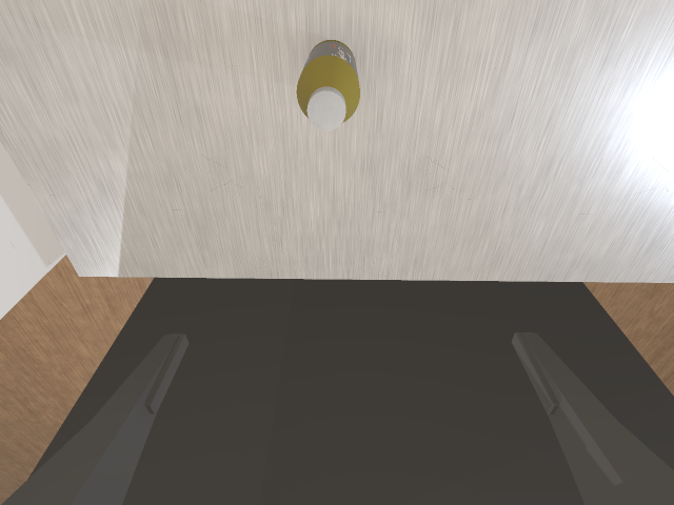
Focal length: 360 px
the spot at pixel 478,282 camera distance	878 mm
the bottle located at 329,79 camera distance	287 mm
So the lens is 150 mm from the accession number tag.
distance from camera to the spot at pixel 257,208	527 mm
